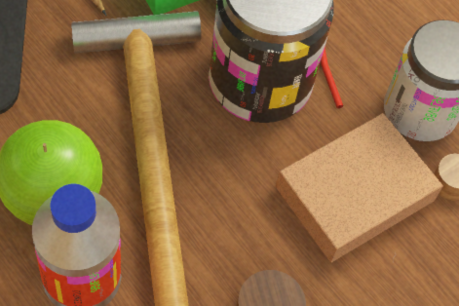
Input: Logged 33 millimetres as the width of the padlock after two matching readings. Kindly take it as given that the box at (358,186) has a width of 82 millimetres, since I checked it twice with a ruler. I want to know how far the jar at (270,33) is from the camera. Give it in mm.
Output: 586 millimetres.
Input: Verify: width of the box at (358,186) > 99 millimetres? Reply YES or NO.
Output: NO
